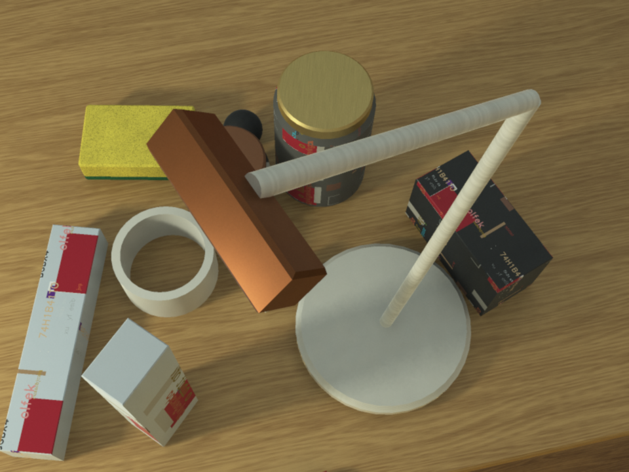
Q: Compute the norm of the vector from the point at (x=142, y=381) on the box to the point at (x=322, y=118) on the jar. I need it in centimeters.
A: 26.3cm.
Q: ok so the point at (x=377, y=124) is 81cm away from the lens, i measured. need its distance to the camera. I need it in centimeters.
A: 81cm.
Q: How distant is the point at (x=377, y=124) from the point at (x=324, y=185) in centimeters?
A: 12.6cm.
